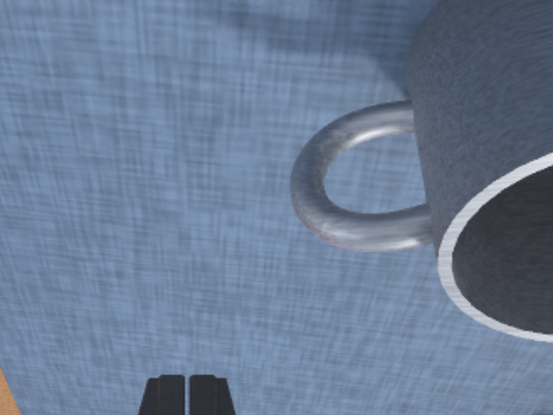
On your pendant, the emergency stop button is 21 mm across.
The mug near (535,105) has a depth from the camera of 136 mm.
